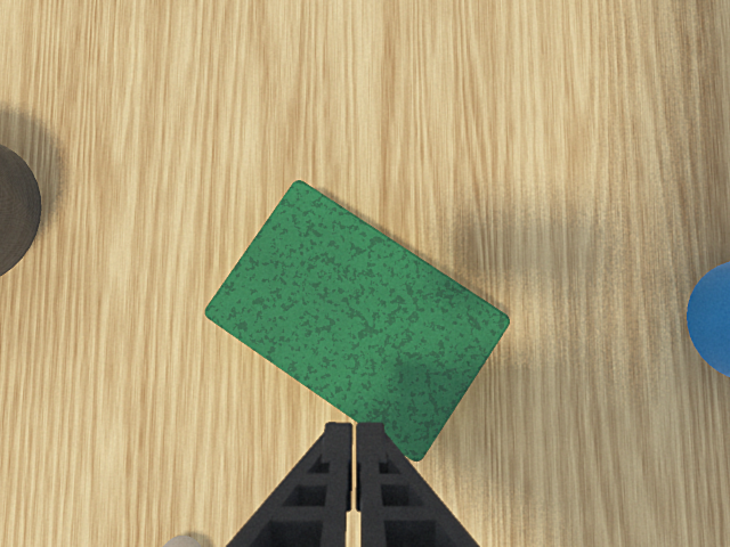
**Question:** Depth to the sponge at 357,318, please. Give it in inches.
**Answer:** 7.5 in

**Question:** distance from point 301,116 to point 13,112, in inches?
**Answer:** 5.2 in

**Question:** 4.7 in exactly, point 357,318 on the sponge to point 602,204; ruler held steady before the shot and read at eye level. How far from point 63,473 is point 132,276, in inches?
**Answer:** 3.5 in

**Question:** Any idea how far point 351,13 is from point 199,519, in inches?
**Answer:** 9.1 in

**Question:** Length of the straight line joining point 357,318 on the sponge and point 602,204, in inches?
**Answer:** 4.7 in

